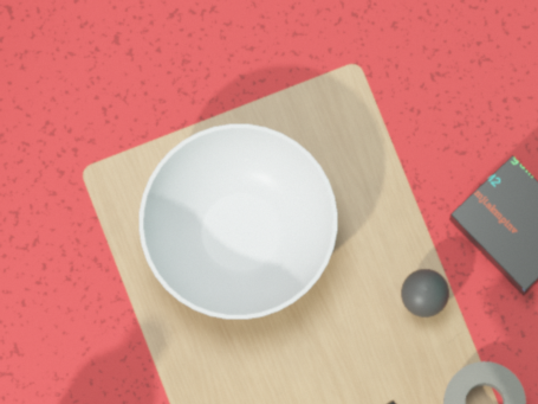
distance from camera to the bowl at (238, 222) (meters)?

2.18

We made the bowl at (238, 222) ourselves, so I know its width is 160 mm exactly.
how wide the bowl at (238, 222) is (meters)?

0.16

